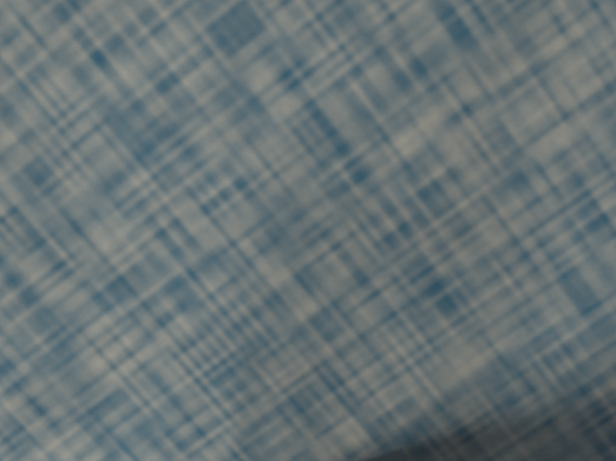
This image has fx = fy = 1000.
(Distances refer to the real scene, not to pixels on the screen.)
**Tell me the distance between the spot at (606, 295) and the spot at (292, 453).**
0.05m.

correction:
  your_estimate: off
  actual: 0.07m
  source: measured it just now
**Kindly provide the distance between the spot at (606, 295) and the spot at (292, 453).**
0.07m.

